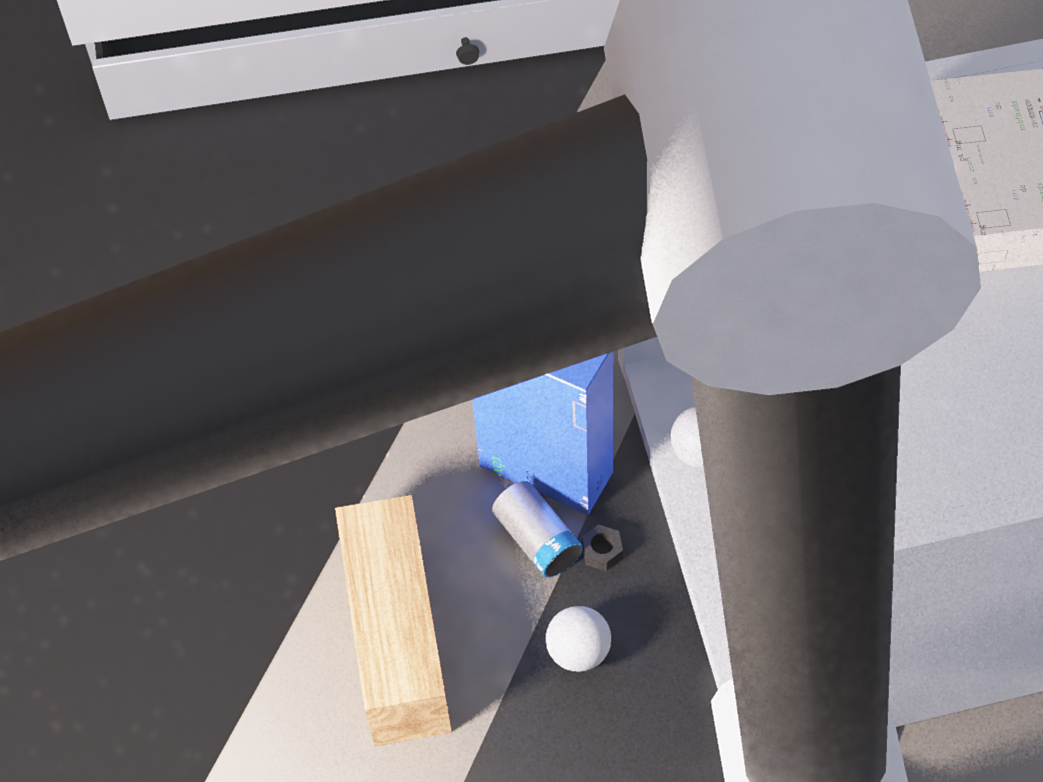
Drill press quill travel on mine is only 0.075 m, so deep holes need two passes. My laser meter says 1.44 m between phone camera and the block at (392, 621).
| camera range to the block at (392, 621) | 1.44 m |
